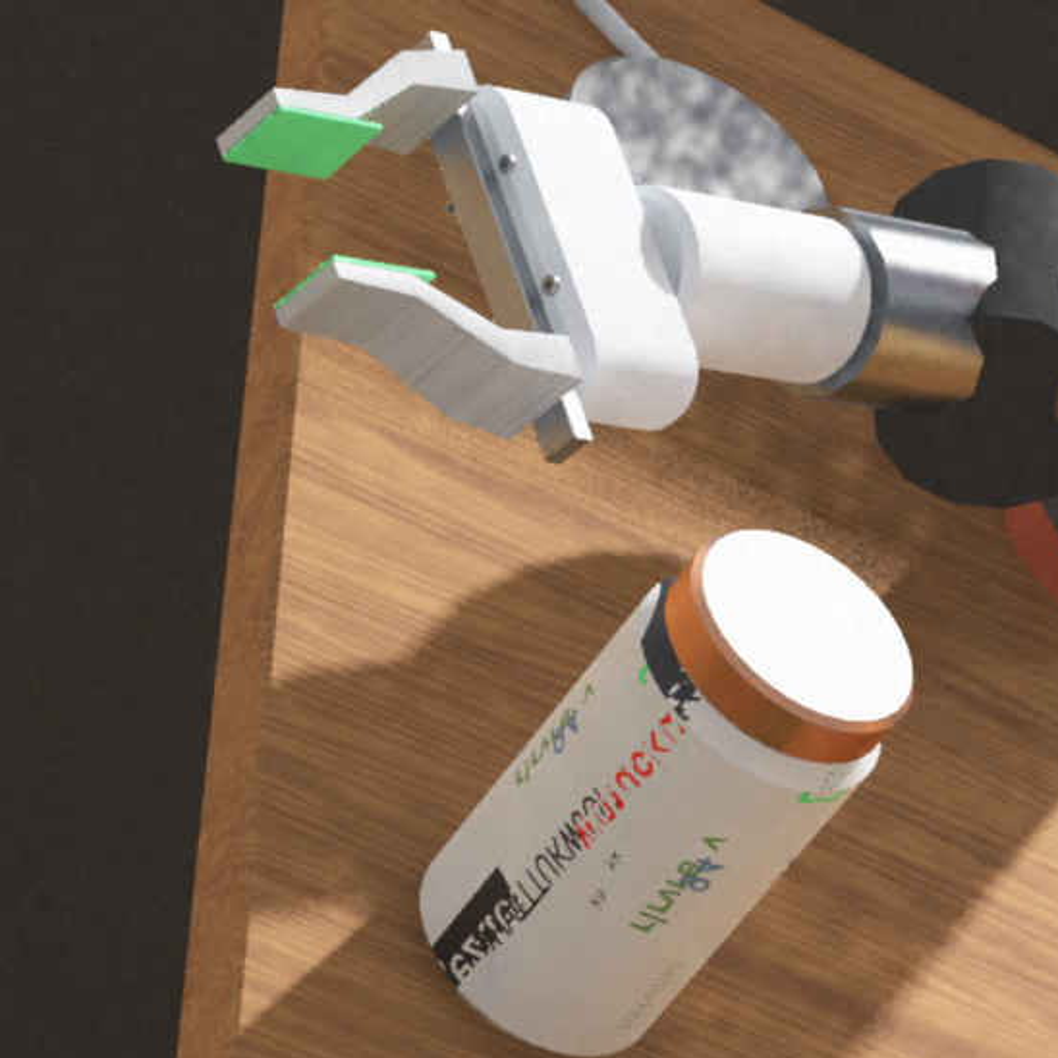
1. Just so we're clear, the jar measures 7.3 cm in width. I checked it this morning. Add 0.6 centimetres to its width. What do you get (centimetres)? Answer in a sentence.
That would be 7.9 centimetres.
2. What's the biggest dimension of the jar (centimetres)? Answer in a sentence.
The longest visible dimension of the jar is 15.6 centimetres.
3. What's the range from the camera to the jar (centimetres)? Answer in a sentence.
The scene depth at the jar is 139.2 centimetres.
